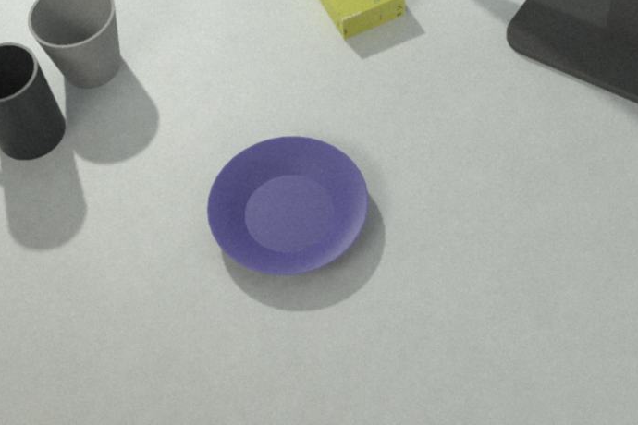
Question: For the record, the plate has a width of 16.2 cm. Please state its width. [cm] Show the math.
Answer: Actual size = 16.2 cm (as stated)
Answer: 16.2 cm
